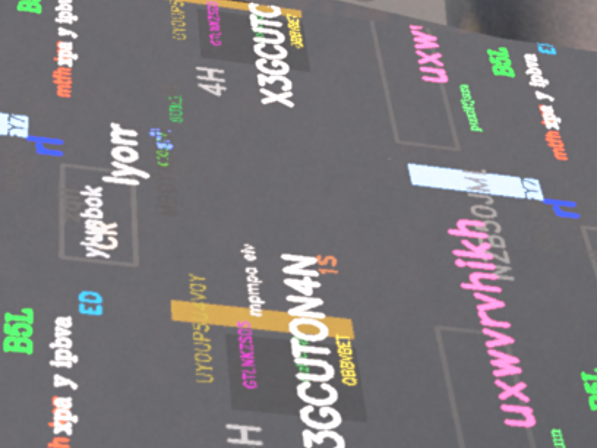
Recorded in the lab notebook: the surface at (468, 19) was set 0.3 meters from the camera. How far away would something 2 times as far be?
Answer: That would be 0.6 meters.
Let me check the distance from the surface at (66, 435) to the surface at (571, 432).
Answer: Straight line: 0.043 meters.
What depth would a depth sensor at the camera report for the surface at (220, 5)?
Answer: The camera is 0.204 meters from the surface at (220, 5).
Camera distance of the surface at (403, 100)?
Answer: That's 0.198 meters.
